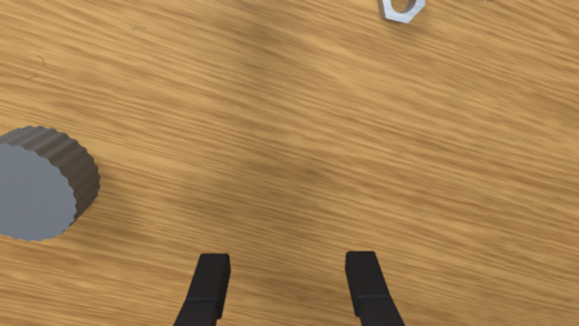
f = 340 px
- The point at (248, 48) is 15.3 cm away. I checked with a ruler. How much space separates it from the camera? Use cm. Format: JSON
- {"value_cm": 15.3}
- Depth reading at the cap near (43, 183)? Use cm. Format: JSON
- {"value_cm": 15.2}
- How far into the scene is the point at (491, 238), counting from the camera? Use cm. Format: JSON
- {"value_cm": 20.1}
